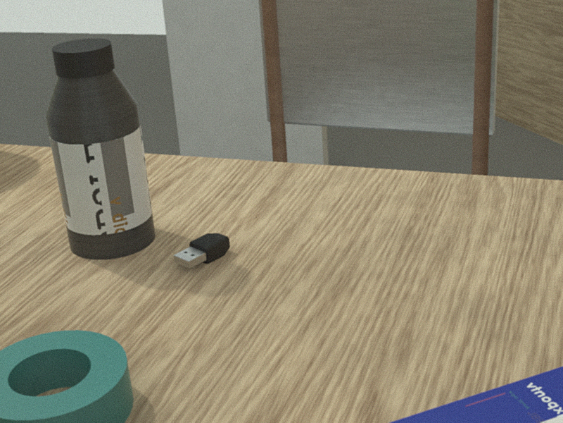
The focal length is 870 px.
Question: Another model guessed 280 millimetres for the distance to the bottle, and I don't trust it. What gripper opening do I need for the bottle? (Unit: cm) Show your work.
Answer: Depth ≈ 45.7 cm
Endpoints: (52, 156), (142, 141)
Span in the image = sqrt((142 - 52)^2 + (156 - 141)^2) = 91 px
Physical span = depth * span in the image / focal length = 45.7 * 91 / 870 = 4.8 cm
